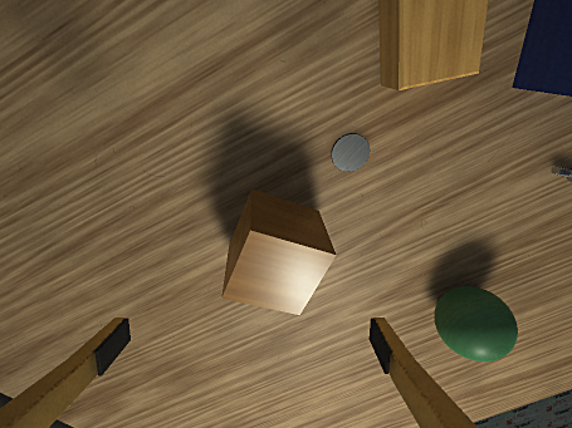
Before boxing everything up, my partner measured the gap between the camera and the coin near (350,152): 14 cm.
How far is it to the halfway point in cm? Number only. 7
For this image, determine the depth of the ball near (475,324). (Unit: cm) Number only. 16.5
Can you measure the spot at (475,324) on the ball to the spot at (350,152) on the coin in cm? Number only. 12.6
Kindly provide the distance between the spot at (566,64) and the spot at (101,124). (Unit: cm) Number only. 19.2
